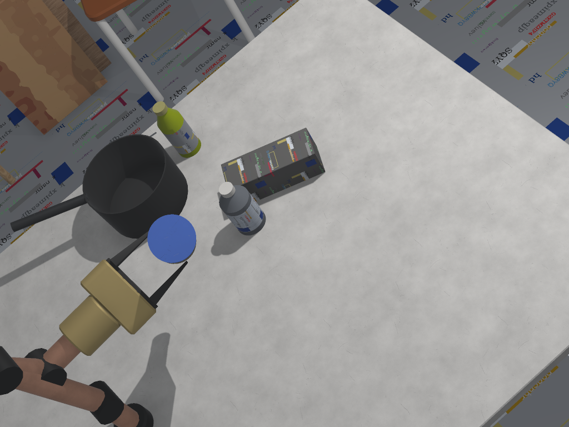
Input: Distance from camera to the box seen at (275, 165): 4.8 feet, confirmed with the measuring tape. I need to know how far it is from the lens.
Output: 4.8 feet
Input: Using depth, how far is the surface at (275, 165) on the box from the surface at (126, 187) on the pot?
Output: ~1 foot
